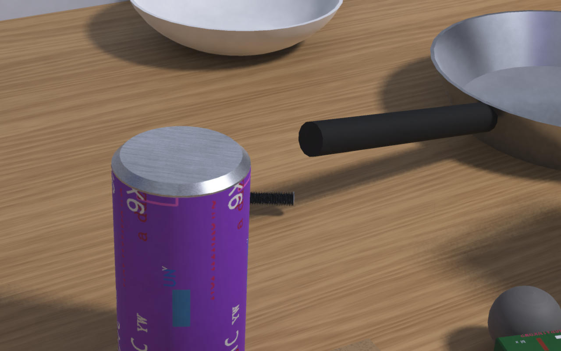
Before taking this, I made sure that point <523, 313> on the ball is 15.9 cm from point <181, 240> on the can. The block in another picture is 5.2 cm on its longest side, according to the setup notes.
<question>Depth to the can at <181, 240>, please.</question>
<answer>about 41.6 cm</answer>
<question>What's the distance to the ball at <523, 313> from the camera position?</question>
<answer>about 46.9 cm</answer>
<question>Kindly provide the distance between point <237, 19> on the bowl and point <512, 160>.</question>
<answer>about 27.7 cm</answer>
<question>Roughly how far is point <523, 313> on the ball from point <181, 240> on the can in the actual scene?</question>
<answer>15.9 cm</answer>
